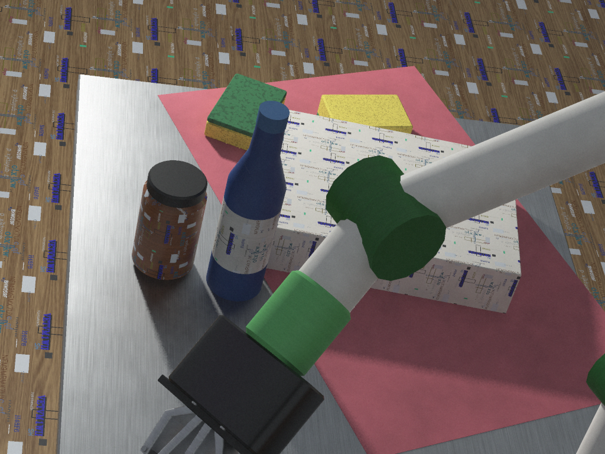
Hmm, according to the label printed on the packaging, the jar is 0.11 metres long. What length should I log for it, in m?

0.11 m

